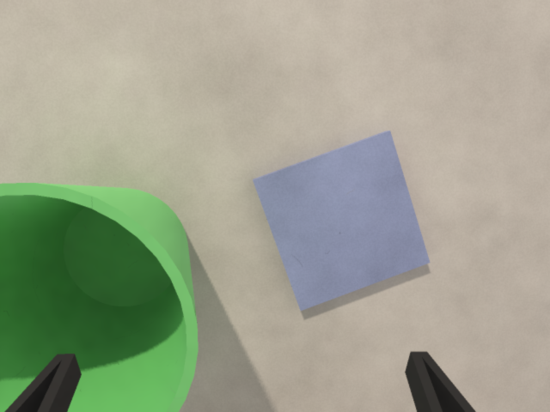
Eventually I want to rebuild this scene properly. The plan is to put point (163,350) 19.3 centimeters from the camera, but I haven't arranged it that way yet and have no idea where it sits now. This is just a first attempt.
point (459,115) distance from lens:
21.6 centimeters
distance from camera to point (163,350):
15.8 centimeters
